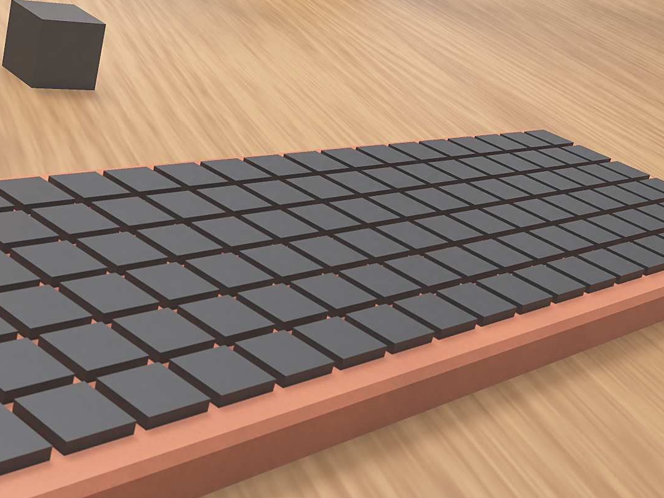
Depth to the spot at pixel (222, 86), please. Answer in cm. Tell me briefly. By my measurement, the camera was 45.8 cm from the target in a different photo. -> Approximately 53.4 cm.
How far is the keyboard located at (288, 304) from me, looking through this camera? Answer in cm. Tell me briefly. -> Roughly 29.1 cm.
